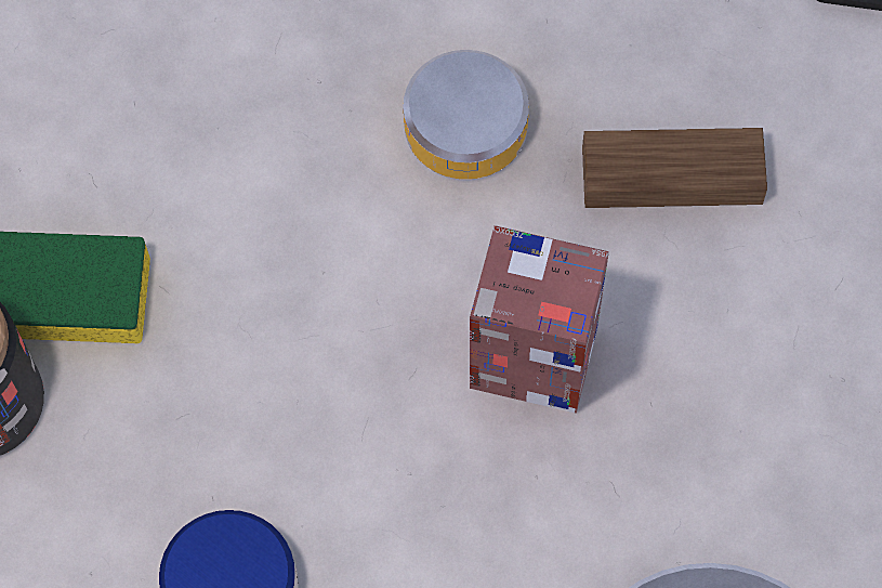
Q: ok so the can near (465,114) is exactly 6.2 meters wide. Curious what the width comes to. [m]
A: About 0.08 meters, going by the photo. Is 6.2 meters a typo?
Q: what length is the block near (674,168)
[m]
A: Roughly 0.12 meters.
